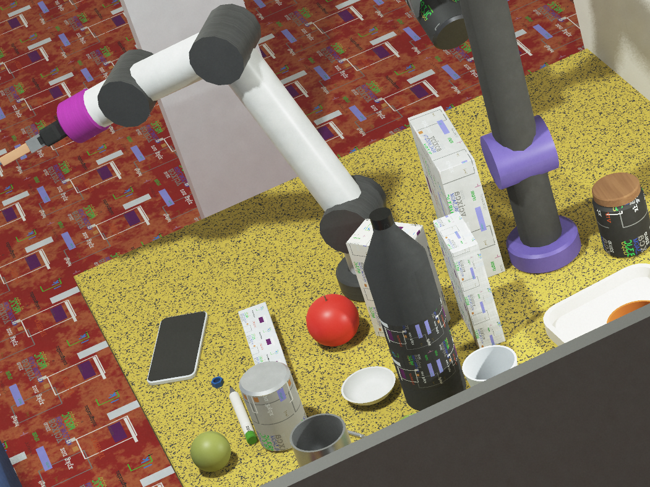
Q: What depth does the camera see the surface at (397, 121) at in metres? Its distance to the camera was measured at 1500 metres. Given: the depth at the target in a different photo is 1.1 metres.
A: It looks closer to 4.81 metres, so I'd double-check that 1500 metres.
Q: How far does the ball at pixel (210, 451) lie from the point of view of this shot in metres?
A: around 2.89 metres
